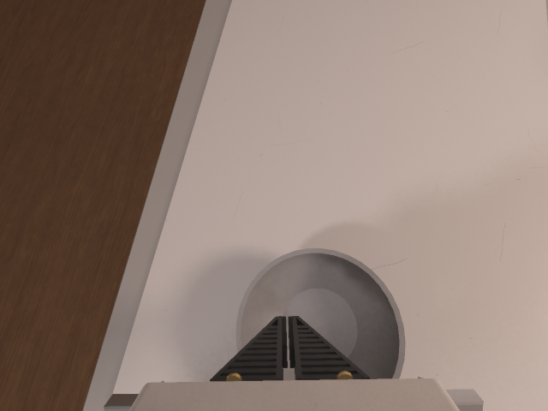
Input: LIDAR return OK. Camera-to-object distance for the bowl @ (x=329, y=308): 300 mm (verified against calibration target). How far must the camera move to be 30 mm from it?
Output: 270 mm
